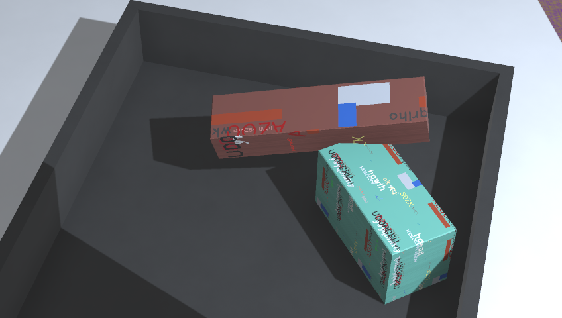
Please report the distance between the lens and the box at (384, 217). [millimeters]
933

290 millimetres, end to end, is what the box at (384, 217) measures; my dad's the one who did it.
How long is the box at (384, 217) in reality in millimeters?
290

